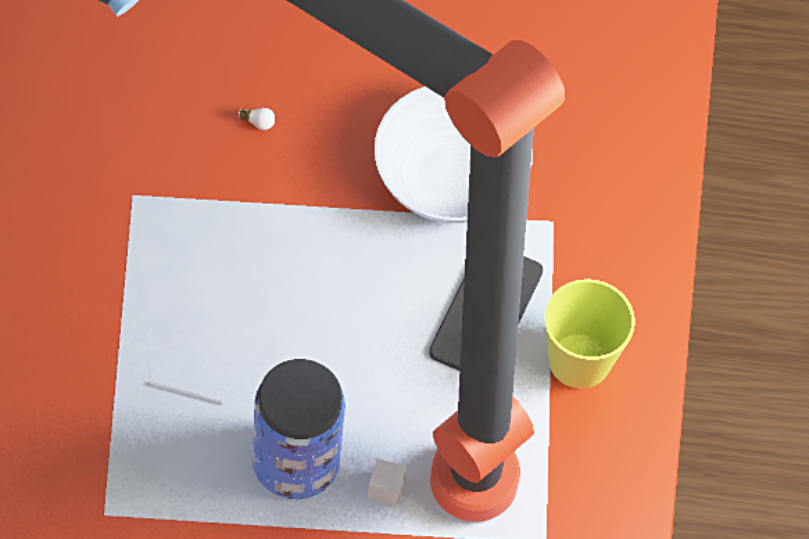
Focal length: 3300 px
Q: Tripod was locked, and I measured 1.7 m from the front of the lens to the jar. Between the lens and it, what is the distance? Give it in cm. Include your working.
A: Depth: about 170.0 cm, as given
There's nothing to calculate: the depth is 170.0 cm.
